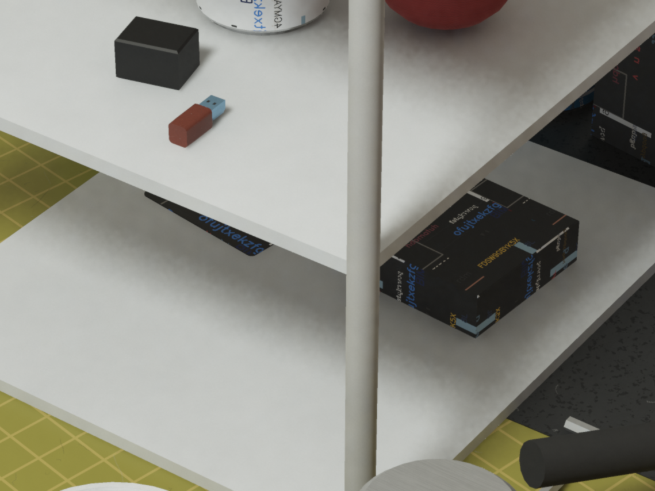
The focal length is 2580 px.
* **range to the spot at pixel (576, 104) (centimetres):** 150
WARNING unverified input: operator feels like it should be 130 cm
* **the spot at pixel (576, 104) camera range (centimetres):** 150
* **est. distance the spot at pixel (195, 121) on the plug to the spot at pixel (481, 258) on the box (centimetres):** 22
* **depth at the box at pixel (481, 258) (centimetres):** 133
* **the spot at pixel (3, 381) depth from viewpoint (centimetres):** 129
